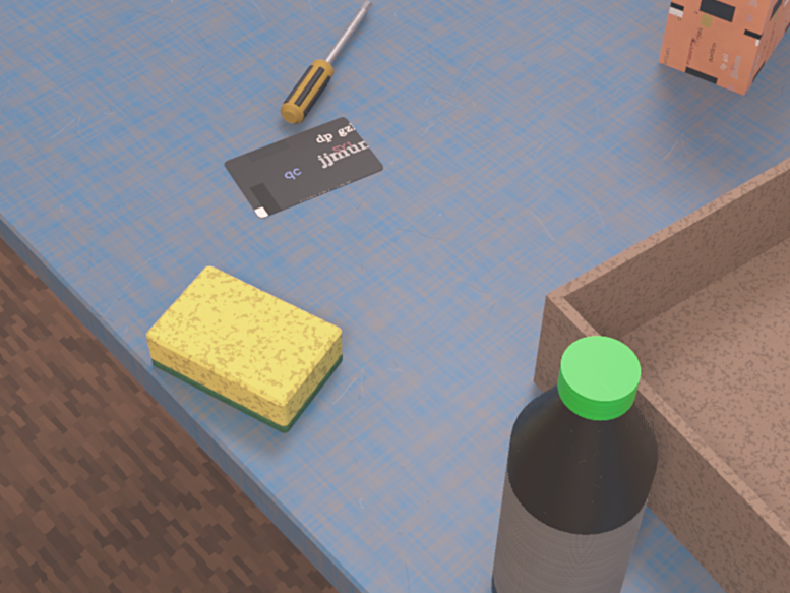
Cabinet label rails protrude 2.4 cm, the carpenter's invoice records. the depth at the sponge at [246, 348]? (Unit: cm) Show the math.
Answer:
Physical span ~ 6.2 cm
Edge pixels: (217, 398), (271, 295)
Span in pixels = sqrt((271 - 217)**2 + (398 - 295)**2) = 116 px
Focal length ~ 1320 px
Depth = focal length * physical span / span in pixels = 1320 * 6.2 / 116 = 70.6 cm
